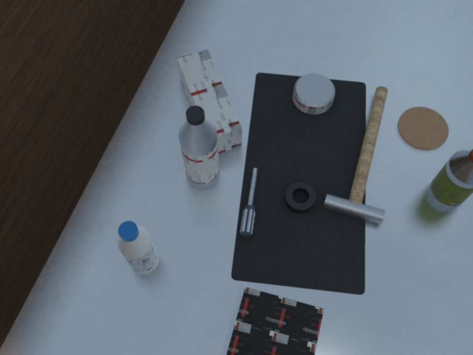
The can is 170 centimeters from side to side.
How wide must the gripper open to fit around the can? About 8.3 centimeters, going by the photo. Is 170 centimeters a typo?
